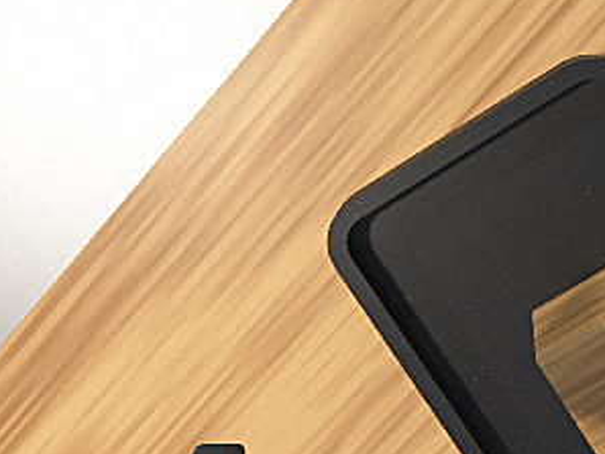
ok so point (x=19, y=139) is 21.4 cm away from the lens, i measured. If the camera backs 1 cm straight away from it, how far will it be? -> 22.4 cm
